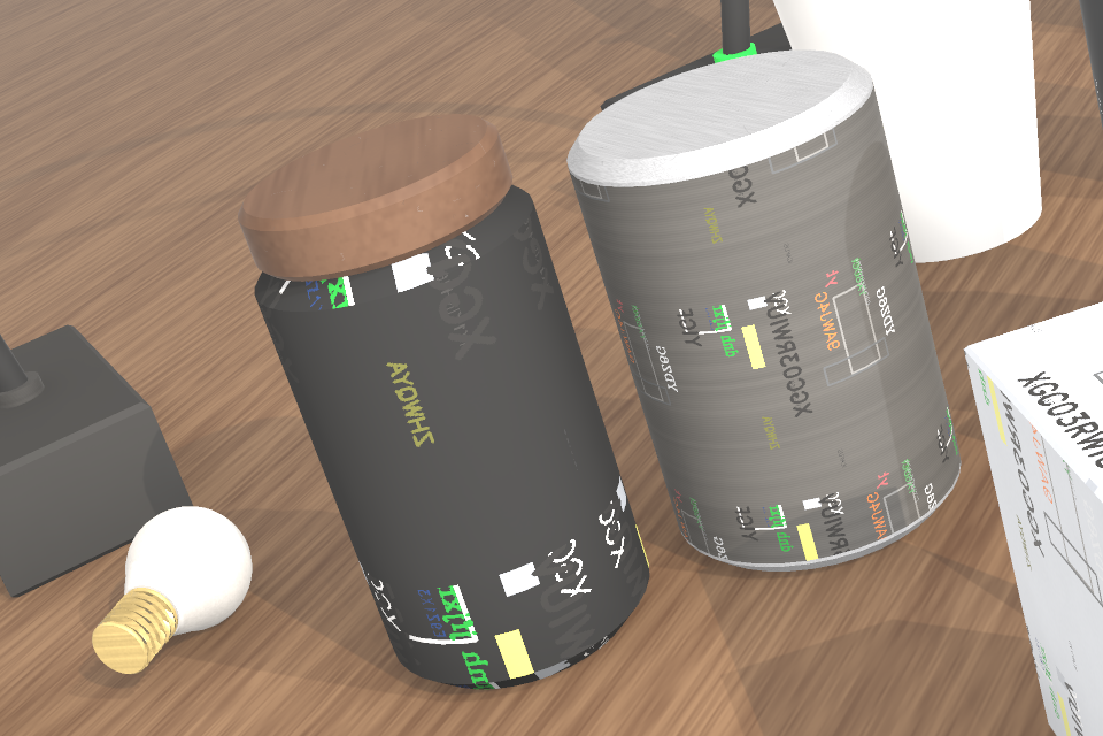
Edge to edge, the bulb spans 0.03 m.
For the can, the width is 0.072 m.
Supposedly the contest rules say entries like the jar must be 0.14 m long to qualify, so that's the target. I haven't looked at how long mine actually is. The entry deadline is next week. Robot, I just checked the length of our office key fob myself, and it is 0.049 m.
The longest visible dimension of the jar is 0.134 m.
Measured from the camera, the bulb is 0.482 m away.
